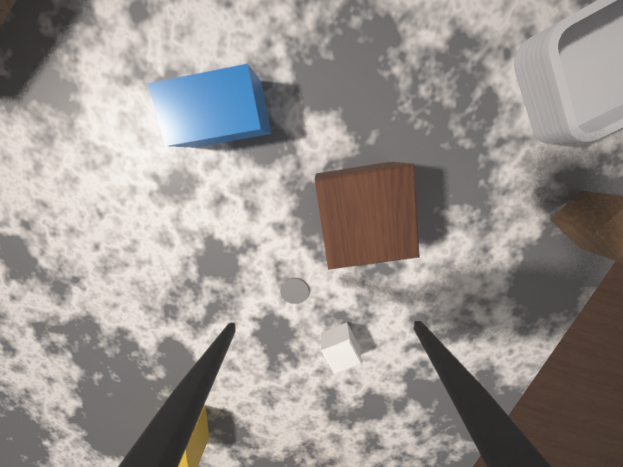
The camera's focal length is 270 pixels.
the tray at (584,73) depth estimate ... 18.8 centimetres
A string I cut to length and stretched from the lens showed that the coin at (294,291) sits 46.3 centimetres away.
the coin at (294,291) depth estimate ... 46.3 centimetres
